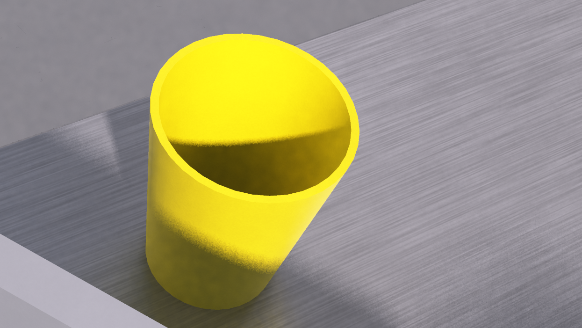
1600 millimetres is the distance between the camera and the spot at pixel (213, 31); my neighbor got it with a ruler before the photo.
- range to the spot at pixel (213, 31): 1600 millimetres
